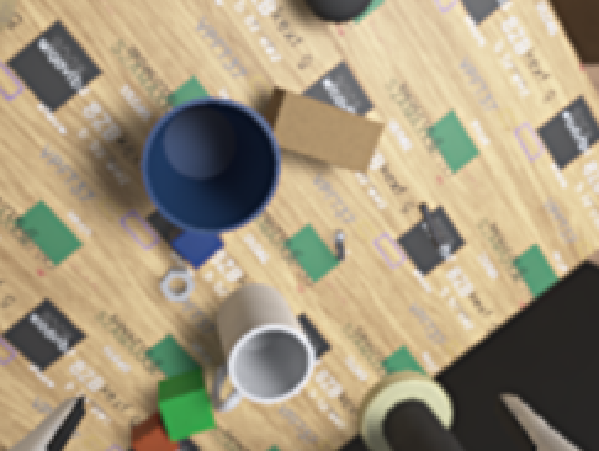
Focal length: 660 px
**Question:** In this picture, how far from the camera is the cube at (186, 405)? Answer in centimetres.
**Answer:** Approx. 55.5 centimetres.

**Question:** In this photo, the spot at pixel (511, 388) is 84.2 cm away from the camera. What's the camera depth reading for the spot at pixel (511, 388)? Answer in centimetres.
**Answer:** 84.2 centimetres.

